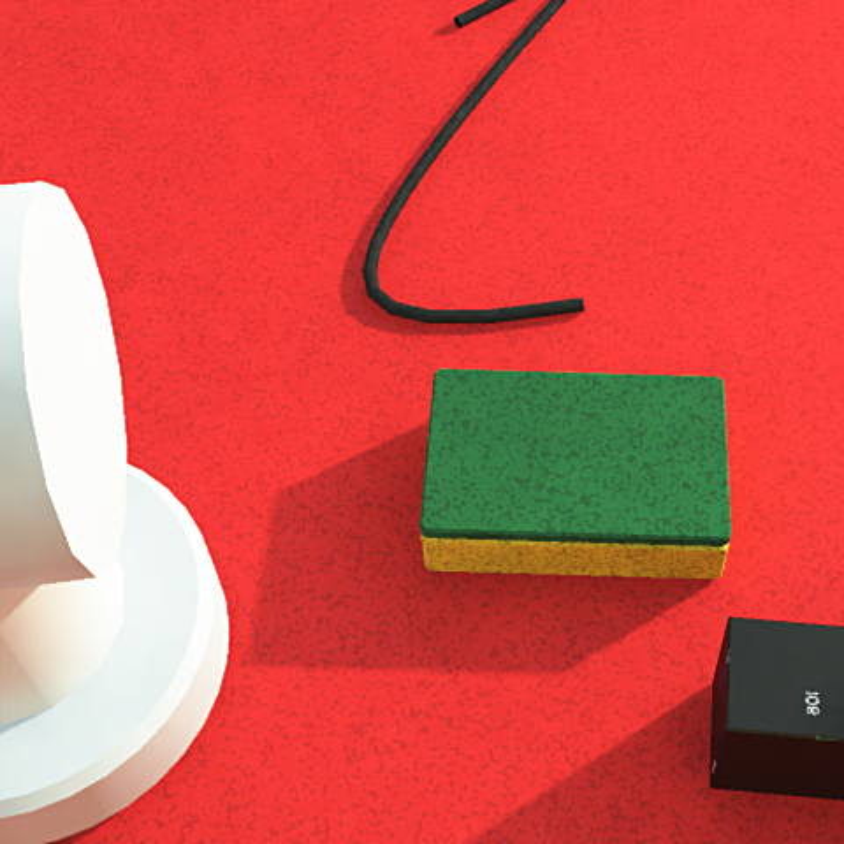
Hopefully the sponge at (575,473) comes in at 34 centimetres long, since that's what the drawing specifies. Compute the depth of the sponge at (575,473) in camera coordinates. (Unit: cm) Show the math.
Real size ≈ 10.6 cm
Opposite edges: (423, 469), (728, 478)
Size in pixels = √((728 − 423)² + (478 − 469)²) = 305 px
Focal length ≈ 1430 px
Depth = focal length × real size / size in pixels = 1430 × 10.6 / 305 = 49.7 cm
